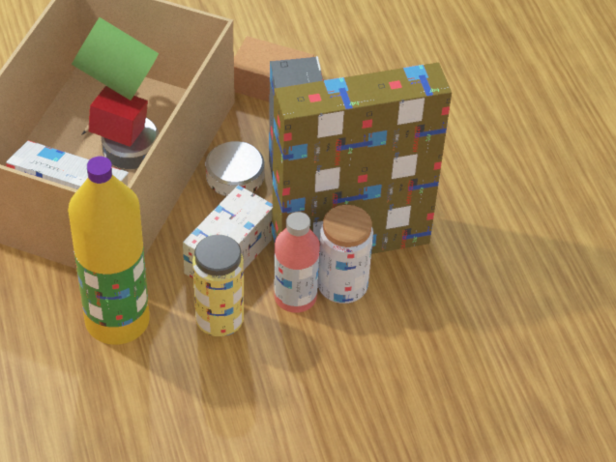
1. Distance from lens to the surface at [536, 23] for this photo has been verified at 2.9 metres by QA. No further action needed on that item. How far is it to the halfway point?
1.45 metres.
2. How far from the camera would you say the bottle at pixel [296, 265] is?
2.35 metres.
